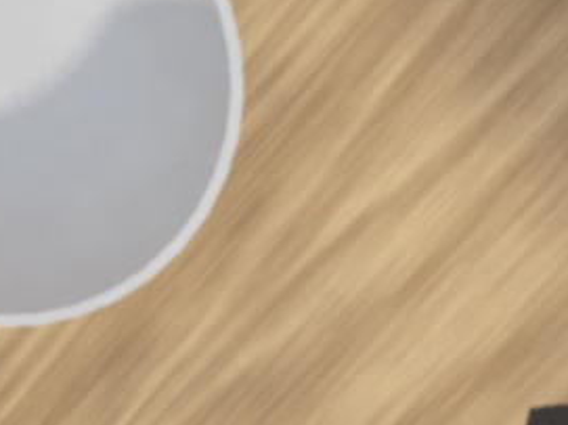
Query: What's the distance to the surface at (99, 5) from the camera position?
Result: About 22.6 cm
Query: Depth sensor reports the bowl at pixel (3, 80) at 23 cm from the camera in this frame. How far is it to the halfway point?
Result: 11.5 cm
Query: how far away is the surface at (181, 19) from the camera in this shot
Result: About 21.7 cm
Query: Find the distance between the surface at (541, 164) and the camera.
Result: About 24.3 cm
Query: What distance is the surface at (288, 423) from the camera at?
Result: About 25.4 cm
